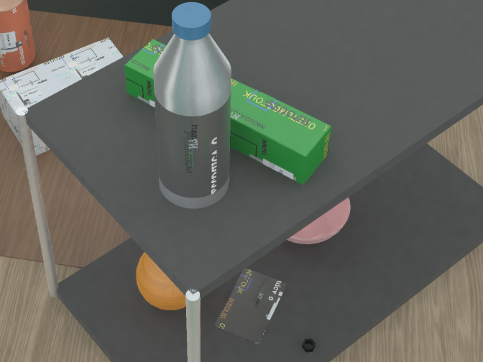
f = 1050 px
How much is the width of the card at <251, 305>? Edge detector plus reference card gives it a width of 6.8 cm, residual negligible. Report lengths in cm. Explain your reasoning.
Real size: about 6.8 cm, as given
There's nothing to calculate: the width is 6.8 cm.
